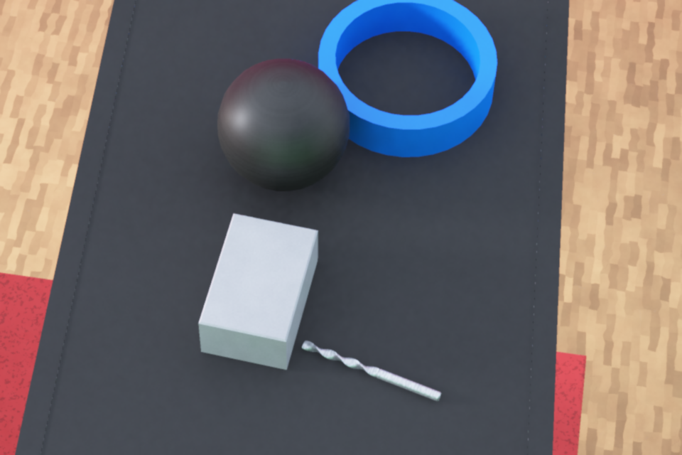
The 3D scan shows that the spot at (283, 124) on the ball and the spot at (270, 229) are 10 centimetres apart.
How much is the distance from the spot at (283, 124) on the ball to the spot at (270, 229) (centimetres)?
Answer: 10cm
